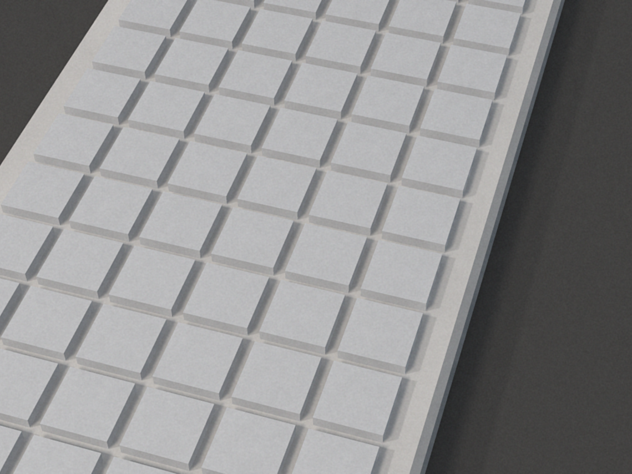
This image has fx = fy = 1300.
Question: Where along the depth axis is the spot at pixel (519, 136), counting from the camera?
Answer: about 349 mm

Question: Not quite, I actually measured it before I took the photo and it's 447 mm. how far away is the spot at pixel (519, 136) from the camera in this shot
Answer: 447 mm

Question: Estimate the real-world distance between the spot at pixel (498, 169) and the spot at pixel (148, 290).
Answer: about 124 mm

